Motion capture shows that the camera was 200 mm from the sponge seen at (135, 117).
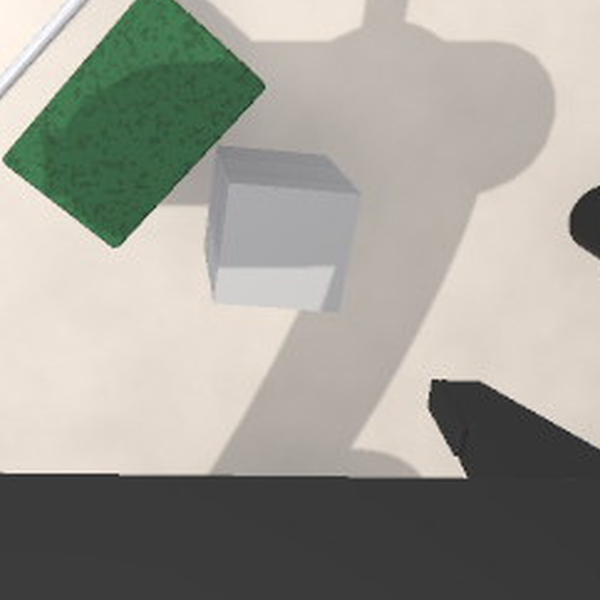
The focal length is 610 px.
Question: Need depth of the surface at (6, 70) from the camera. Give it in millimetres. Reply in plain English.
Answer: That's 201 mm.

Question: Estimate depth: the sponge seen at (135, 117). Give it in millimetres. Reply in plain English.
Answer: Using the given value, 200 mm.

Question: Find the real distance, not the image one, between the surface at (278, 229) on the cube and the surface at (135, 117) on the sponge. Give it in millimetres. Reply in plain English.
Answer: I get 64 mm.

